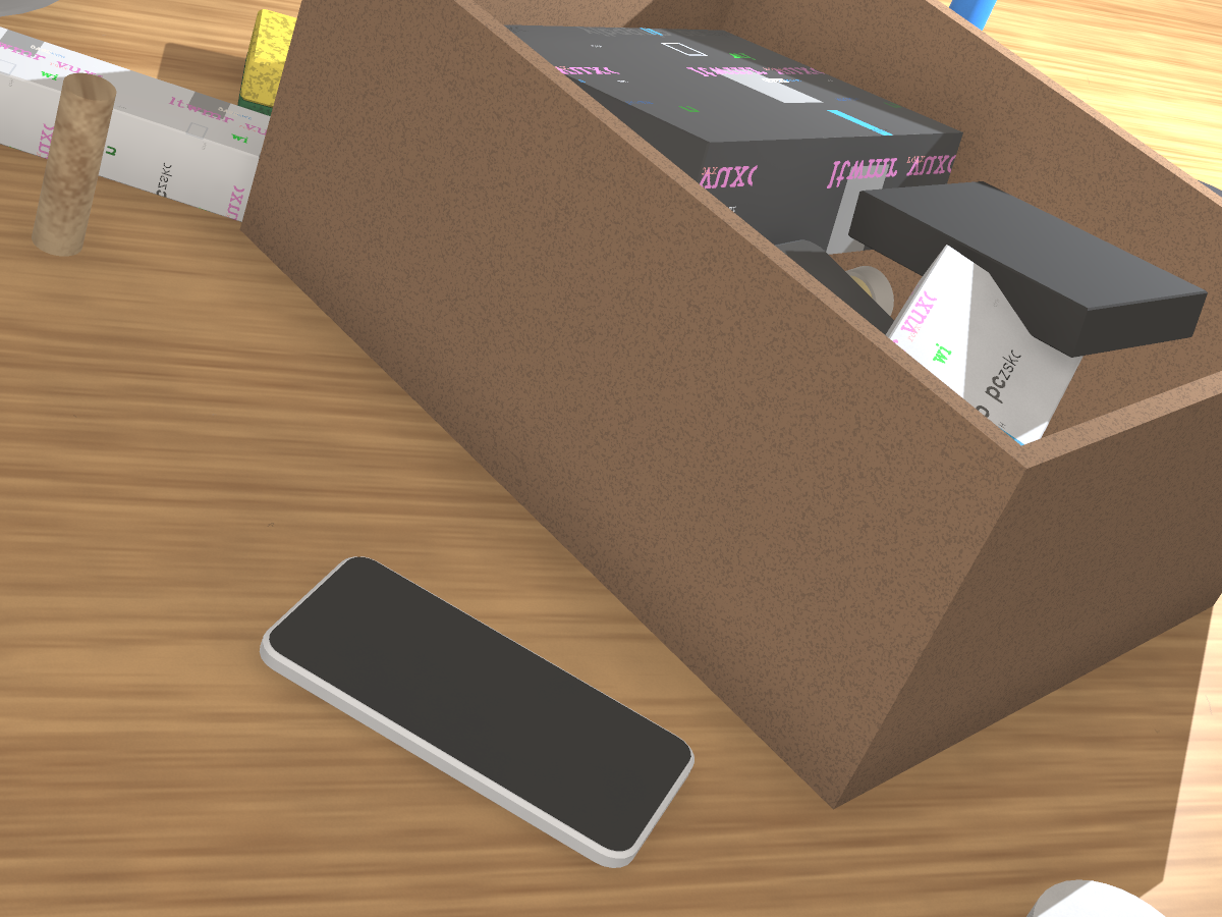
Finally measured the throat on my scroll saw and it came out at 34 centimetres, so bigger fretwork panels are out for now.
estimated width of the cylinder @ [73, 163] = 2.1 centimetres.
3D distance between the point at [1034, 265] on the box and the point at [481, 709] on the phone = 31.1 centimetres.
